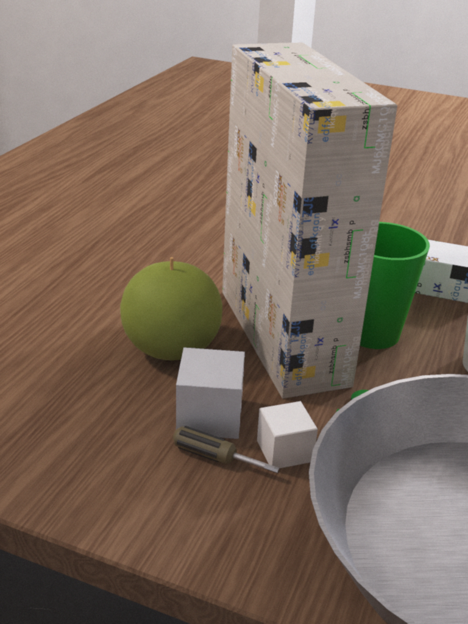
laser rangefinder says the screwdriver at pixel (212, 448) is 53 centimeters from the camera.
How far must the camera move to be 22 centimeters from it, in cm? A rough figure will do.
31 centimeters
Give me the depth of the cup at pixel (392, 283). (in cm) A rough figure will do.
62 centimeters
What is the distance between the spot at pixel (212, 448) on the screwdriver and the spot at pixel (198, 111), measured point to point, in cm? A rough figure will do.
77 centimeters
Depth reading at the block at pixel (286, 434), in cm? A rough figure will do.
52 centimeters
